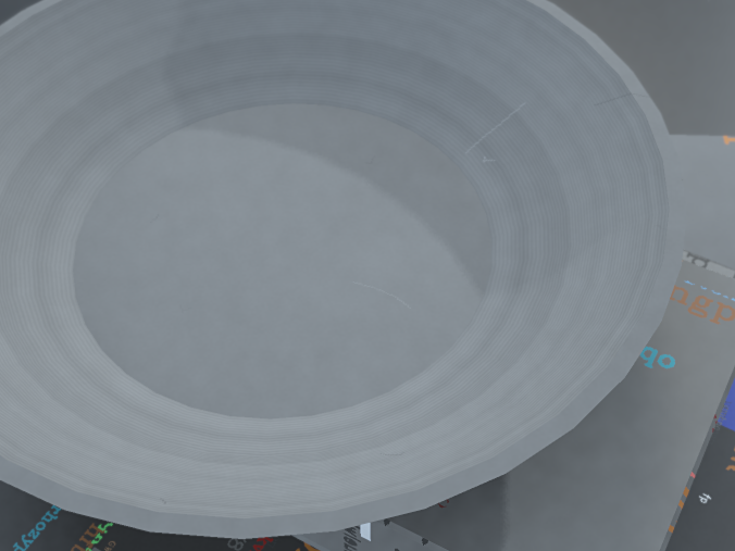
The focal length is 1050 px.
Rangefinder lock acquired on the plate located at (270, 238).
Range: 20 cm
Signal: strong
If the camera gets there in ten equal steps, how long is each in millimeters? 20 millimeters.
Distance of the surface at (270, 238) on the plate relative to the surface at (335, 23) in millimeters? Around 56 millimeters.
